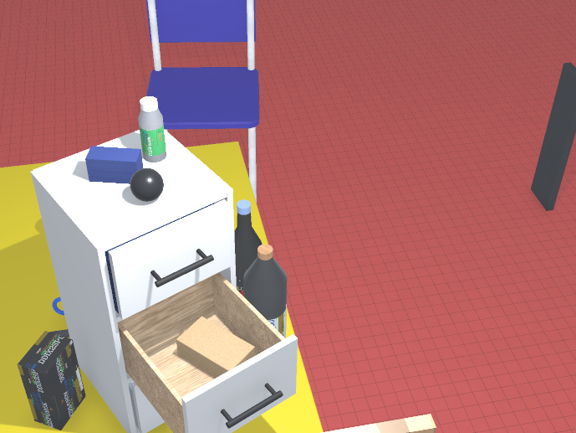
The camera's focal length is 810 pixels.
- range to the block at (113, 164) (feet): 4.6
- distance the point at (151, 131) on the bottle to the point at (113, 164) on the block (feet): 0.3
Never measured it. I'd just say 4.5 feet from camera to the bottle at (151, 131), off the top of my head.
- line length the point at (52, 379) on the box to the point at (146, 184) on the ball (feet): 1.5
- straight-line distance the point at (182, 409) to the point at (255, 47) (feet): 11
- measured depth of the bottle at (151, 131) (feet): 4.7
